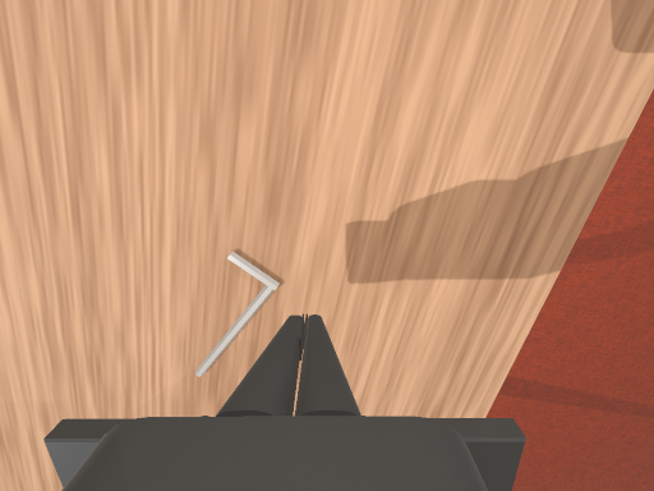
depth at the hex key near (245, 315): 0.159 m.
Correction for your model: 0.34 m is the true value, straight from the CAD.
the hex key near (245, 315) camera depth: 0.34 m.
